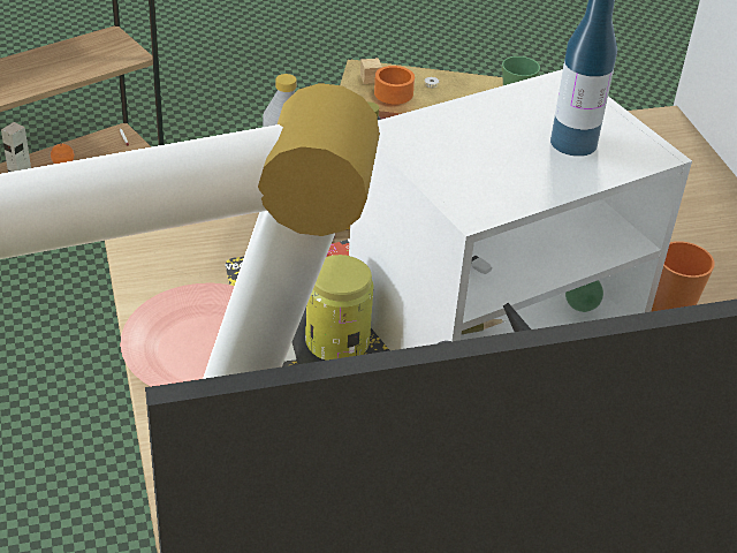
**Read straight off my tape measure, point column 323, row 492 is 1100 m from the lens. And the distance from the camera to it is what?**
Roughly 1057 millimetres. The 1100 m figure must have the wrong number or unit.

